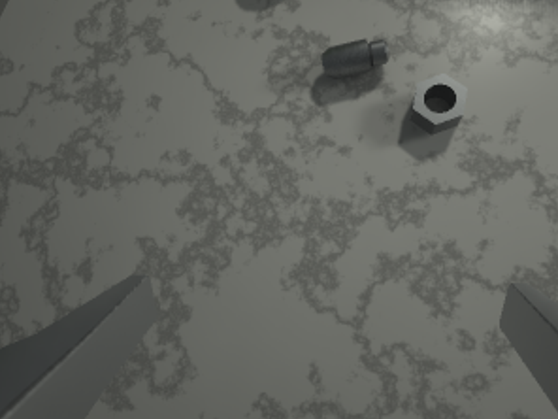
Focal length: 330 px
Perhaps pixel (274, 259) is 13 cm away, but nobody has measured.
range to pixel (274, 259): 23 cm
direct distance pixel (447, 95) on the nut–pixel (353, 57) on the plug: 7 cm
